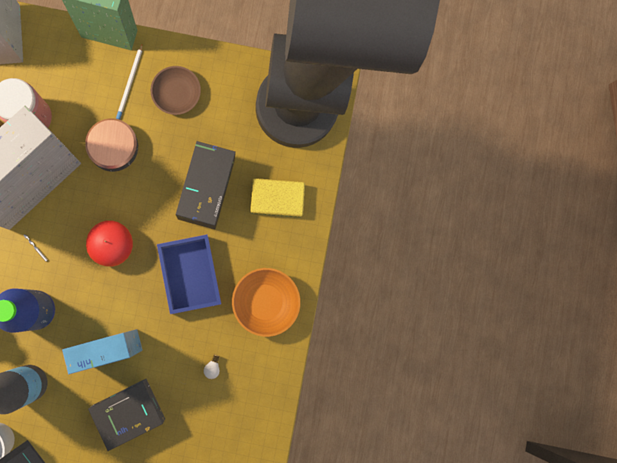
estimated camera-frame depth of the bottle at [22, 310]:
104 cm.
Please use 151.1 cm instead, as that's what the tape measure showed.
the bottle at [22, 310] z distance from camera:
151.1 cm.
